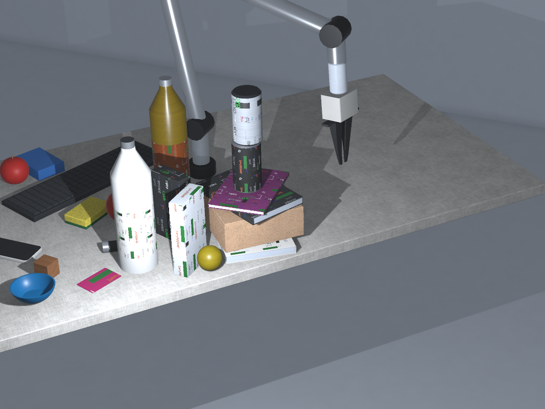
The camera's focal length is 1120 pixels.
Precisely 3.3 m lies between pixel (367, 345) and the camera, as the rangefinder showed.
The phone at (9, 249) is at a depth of 2.24 m.
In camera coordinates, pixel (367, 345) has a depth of 3.3 m.
